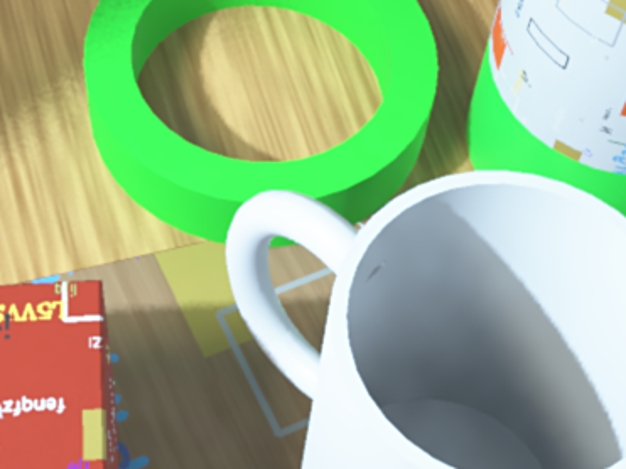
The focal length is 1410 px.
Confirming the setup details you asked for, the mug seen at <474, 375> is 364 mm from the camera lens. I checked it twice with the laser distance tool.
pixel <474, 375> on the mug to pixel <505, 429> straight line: 23 mm
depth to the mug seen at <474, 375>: 364 mm
